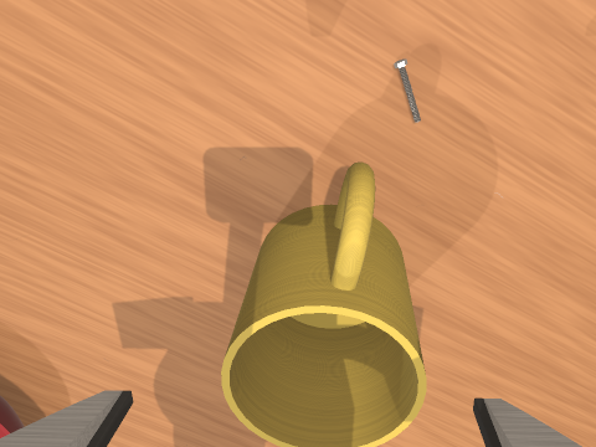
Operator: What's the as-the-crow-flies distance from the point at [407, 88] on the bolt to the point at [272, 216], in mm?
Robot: ~87 millimeters
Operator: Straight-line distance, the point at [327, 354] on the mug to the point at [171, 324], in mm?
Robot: ~91 millimeters
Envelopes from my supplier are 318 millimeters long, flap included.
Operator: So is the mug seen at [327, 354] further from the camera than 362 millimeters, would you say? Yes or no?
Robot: No
